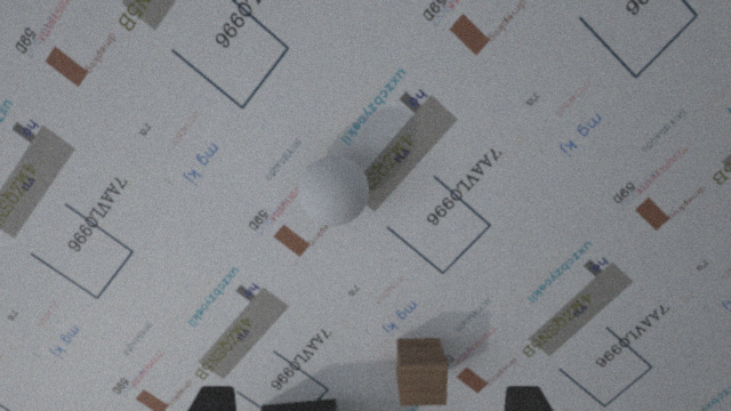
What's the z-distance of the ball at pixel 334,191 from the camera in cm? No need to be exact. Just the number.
22

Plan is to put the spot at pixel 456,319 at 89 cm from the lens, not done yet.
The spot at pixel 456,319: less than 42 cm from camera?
yes

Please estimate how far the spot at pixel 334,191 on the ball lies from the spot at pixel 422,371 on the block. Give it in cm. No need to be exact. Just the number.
13

